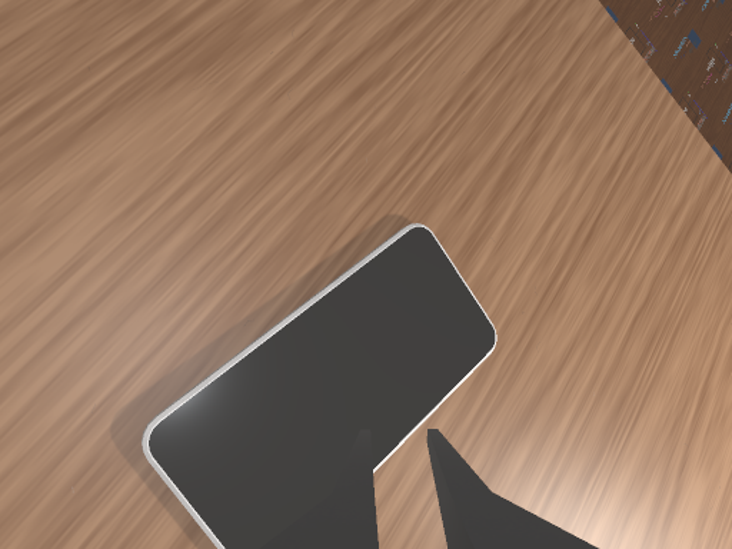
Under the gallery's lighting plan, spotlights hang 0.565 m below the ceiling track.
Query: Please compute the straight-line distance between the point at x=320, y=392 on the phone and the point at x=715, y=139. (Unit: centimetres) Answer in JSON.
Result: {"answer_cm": 164.2}
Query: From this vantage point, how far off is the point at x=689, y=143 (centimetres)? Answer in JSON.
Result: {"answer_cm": 37.1}
